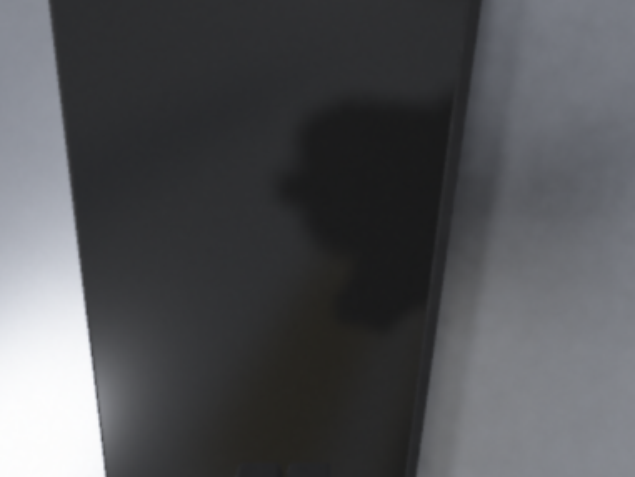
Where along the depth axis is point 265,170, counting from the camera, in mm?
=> 117
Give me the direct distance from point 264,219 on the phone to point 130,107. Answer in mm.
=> 30
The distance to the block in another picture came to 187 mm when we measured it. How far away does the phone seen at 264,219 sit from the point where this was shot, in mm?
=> 121
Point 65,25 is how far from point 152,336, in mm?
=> 59
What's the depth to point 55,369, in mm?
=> 159
